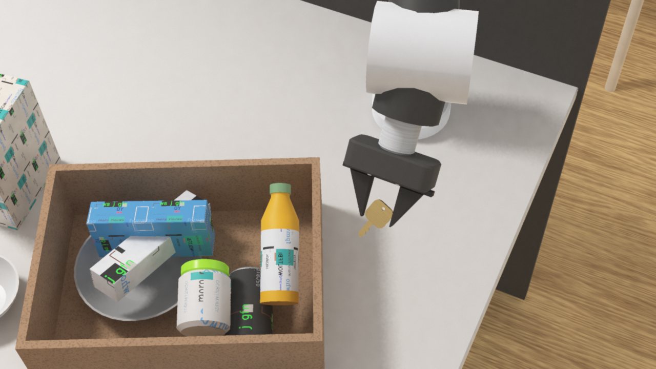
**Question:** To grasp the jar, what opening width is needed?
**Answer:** About 7.1 cm.

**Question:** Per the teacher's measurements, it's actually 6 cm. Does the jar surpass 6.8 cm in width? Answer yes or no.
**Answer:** No.

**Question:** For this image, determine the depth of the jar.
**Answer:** About 112.4 cm.

